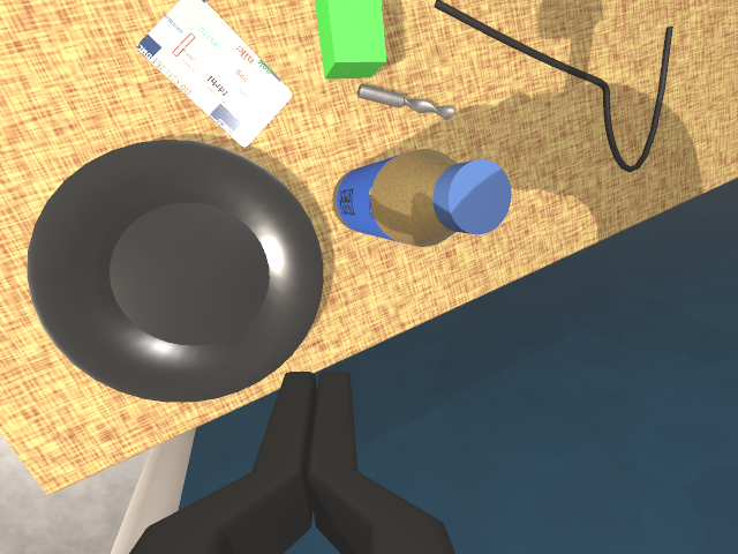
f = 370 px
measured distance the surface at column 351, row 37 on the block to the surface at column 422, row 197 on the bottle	14.7 cm
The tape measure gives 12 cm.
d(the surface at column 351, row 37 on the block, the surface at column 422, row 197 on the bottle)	12 cm
